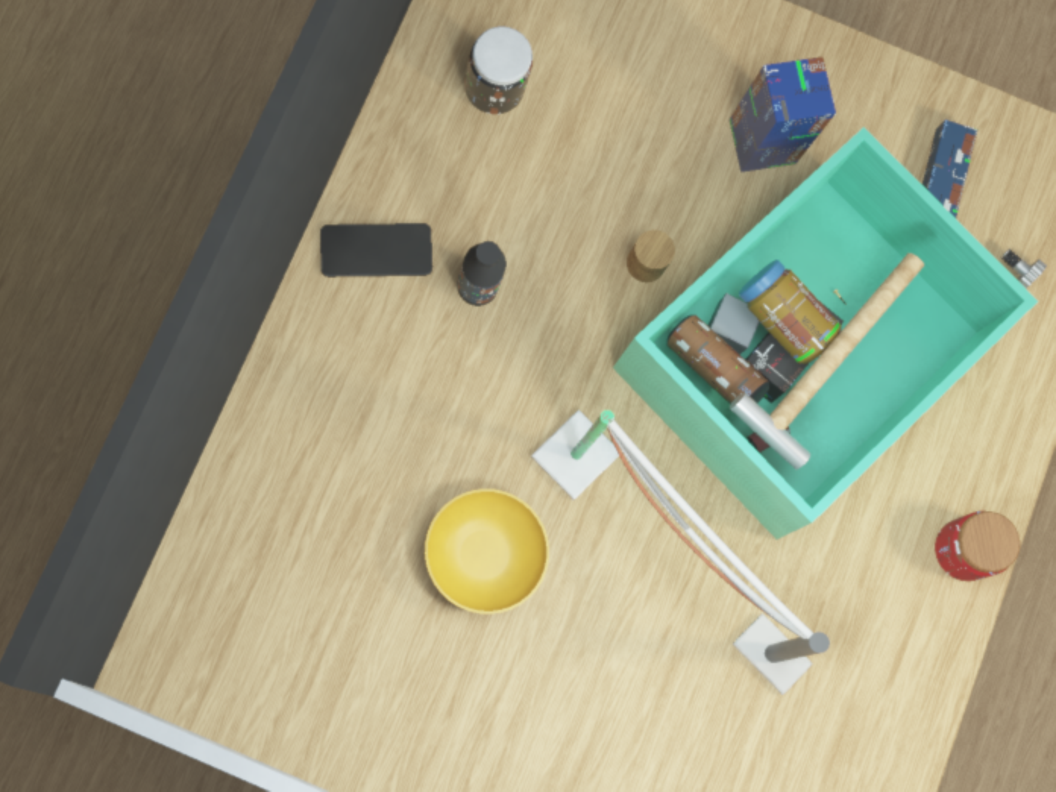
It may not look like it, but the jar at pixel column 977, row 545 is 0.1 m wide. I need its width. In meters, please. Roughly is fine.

0.1

